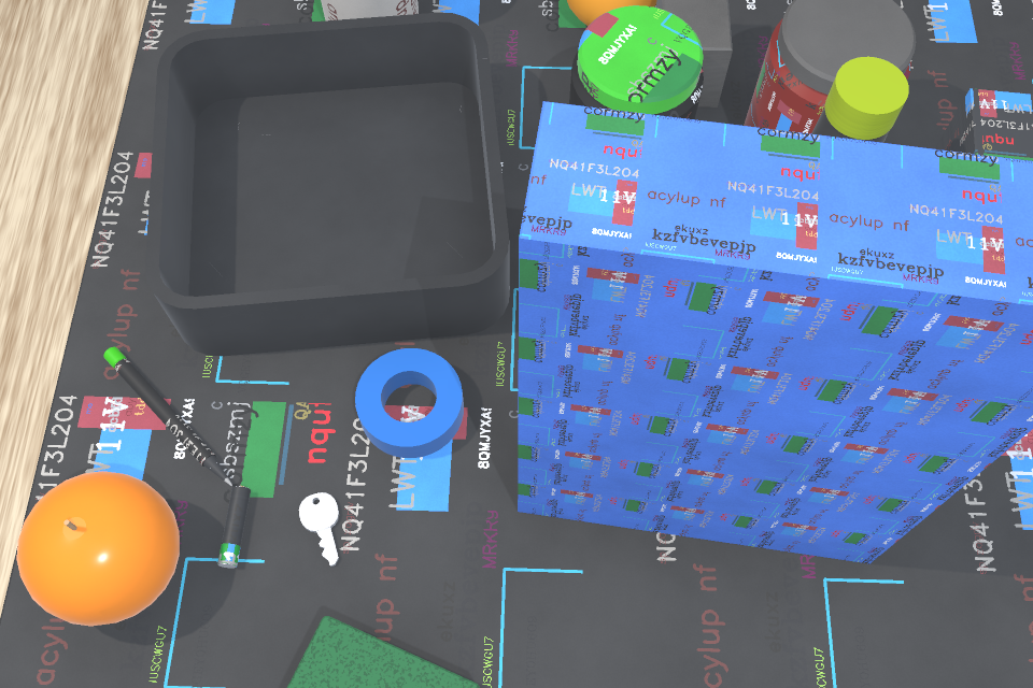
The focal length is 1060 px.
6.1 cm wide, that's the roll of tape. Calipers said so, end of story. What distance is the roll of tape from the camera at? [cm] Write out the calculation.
Actual size ≈ 6.1 cm (given)
Edge pixels: (355, 403), (463, 403)
Size in pixels = 463 − 355 = 108 px
Distance from the camera = focal length × actual size ÷ size in pixels = 1060 × 6.1 ÷ 108 = 59.9 cm
